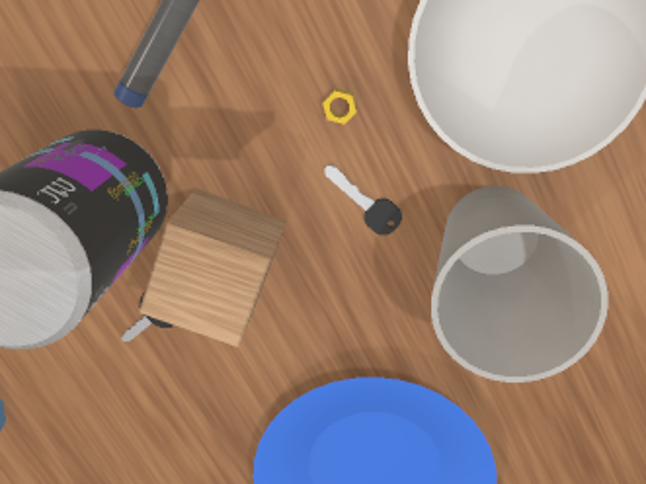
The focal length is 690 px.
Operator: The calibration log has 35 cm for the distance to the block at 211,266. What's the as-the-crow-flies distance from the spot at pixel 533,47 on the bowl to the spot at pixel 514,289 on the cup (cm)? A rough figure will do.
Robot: approx. 13 cm
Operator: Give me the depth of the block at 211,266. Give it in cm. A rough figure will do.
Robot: 35 cm
